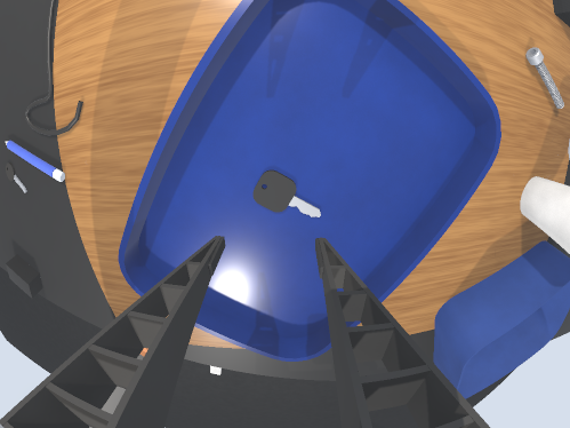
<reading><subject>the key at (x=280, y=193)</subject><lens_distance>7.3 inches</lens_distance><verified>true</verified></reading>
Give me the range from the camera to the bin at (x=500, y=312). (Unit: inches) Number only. 7.5
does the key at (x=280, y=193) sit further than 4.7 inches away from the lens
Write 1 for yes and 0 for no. 1
